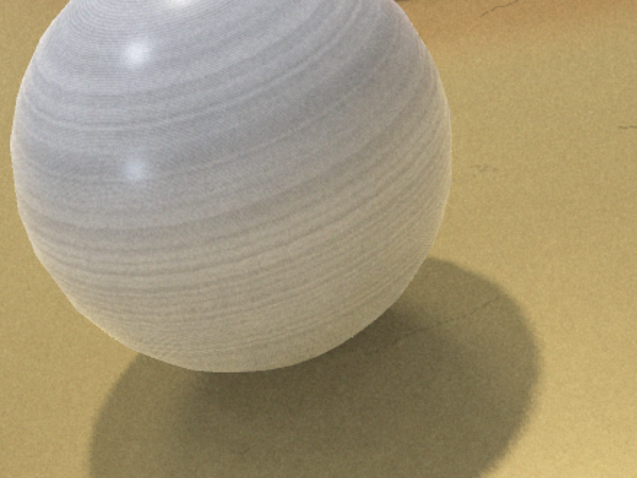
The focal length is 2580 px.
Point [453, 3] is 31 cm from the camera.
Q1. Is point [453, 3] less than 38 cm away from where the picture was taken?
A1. Yep

